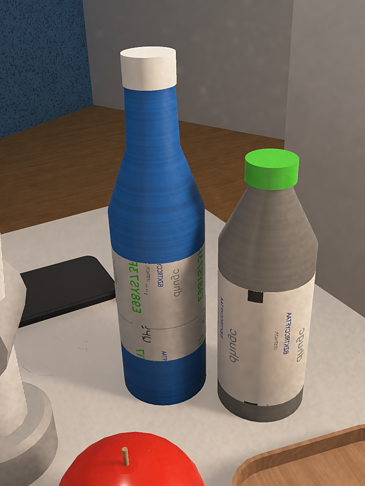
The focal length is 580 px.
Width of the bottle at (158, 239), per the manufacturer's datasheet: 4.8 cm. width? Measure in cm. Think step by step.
Real size ~ 4.8 cm (from the question)
No estimate is needed, so the answer is 4.8 cm.
